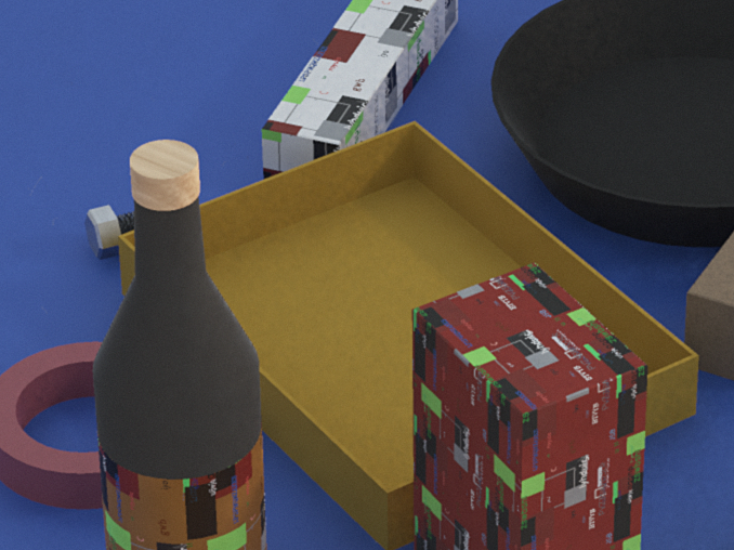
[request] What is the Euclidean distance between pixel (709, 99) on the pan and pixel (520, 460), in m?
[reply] 0.54m
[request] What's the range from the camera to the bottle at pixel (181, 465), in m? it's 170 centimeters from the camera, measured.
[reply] 1.7m
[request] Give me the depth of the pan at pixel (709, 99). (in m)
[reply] 2.22m
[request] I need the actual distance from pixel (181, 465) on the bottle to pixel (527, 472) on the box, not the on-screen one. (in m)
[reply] 0.17m
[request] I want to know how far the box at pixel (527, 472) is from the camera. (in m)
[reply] 1.73m
